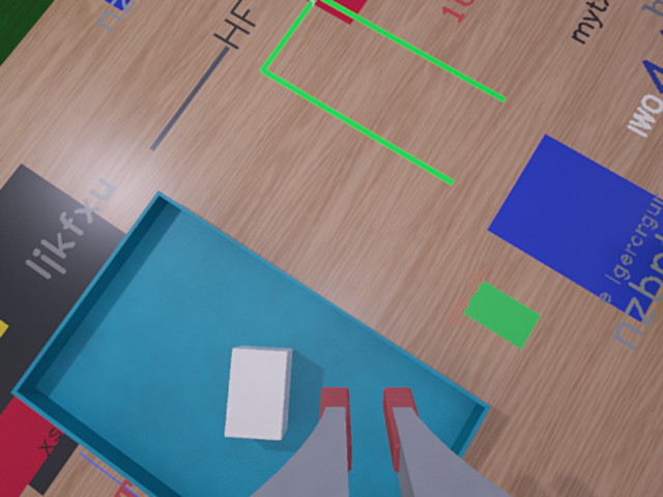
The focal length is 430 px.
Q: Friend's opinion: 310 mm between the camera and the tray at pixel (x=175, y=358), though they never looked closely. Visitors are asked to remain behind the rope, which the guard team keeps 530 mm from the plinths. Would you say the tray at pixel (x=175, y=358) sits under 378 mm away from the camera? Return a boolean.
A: True
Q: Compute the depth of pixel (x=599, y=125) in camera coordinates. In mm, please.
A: 274 mm
